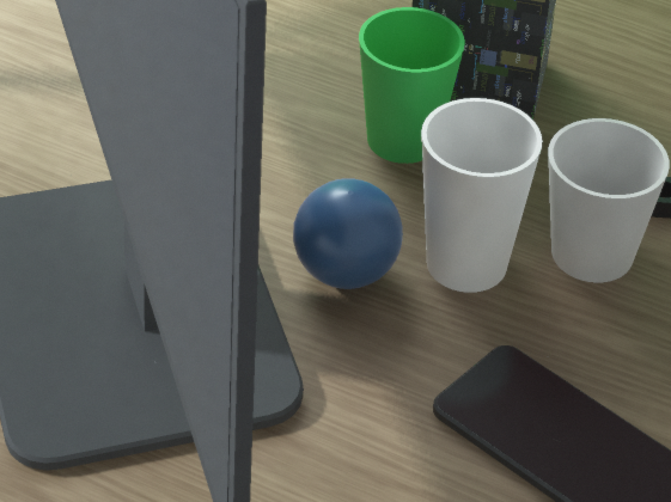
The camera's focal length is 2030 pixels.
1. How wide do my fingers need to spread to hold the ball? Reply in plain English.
6.4 centimeters wide.
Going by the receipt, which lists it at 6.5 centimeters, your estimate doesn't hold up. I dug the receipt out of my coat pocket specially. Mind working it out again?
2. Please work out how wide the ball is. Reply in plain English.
6.5 centimeters, as you mentioned.
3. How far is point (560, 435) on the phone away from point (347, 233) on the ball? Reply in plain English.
17.4 centimeters
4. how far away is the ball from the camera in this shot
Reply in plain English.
It's 121.5 centimeters away.
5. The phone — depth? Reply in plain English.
Depth: 116.5 centimeters.
